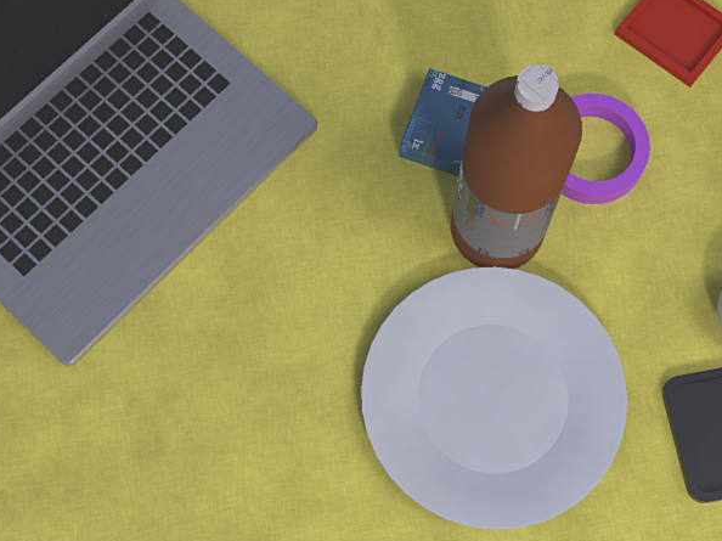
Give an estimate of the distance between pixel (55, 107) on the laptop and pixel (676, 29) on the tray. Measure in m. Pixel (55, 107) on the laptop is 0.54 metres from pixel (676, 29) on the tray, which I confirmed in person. 0.54 metres
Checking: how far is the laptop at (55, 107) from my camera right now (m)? 1.17 metres
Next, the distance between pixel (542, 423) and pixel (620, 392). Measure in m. 0.07 metres
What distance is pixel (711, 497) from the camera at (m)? 1.08 metres
